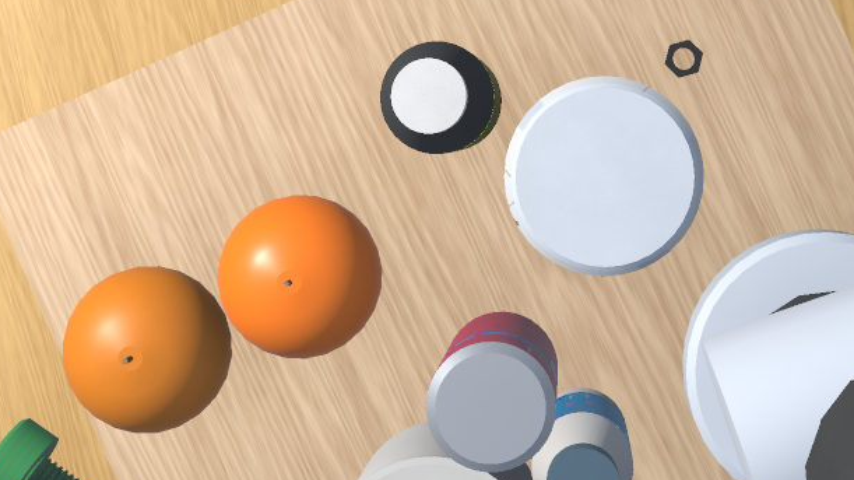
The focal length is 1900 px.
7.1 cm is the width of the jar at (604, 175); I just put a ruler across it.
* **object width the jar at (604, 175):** 7.1 cm
